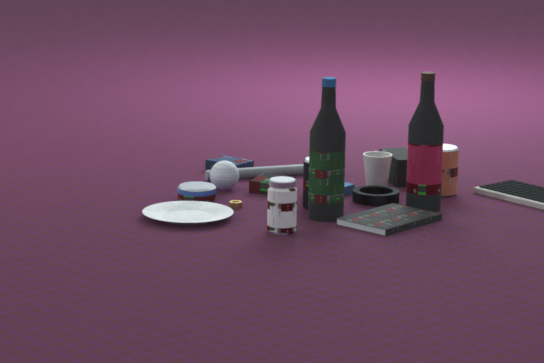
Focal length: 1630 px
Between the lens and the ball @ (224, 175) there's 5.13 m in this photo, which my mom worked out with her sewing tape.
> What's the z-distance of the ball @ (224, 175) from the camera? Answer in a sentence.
The ball @ (224, 175) sits 5.13 m from the camera.
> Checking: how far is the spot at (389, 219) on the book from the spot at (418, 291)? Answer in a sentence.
Taking depth into account, the spot at (389, 219) on the book and the spot at (418, 291) are 0.66 m apart.
